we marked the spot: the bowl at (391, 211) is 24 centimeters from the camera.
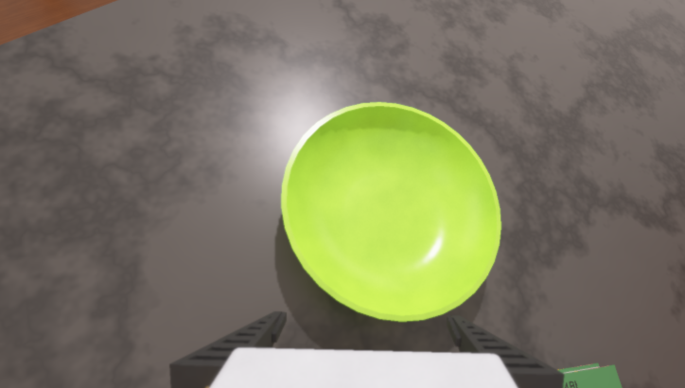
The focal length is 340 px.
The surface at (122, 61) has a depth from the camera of 24.8 centimeters.
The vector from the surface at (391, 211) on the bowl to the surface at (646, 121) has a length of 30.5 centimeters.
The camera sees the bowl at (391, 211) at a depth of 24 centimeters.
